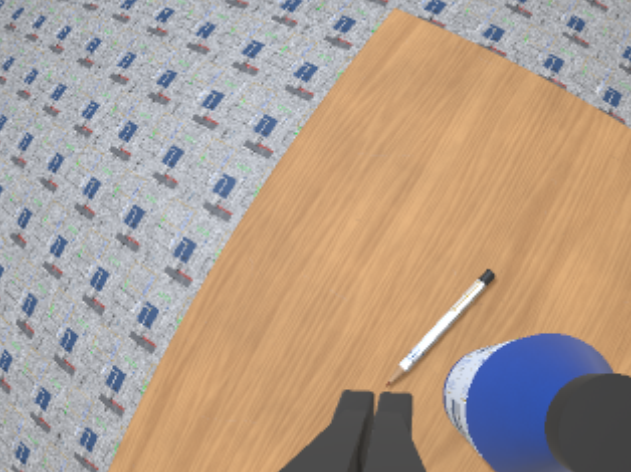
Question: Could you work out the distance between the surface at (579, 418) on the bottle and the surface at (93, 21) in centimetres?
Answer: 164

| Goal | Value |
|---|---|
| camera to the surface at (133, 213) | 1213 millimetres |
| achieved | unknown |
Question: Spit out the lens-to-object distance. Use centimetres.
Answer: 114.4

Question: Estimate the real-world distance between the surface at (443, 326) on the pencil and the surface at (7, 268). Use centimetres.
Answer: 128.7

